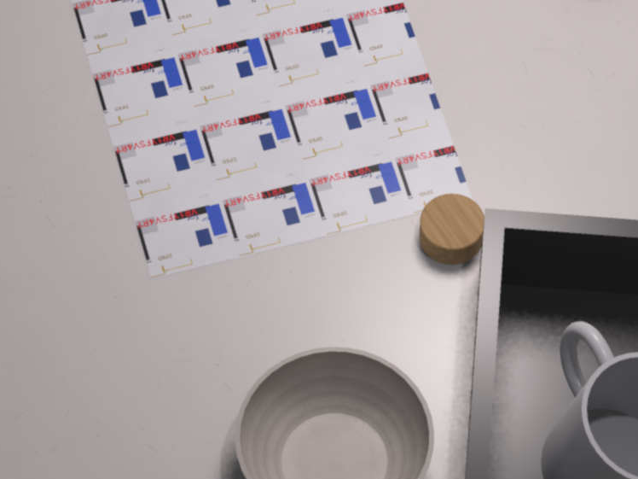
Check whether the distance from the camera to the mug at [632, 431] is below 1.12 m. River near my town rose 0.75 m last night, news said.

no

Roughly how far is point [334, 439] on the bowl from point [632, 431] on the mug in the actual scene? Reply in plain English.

They're about 0.18 m apart.

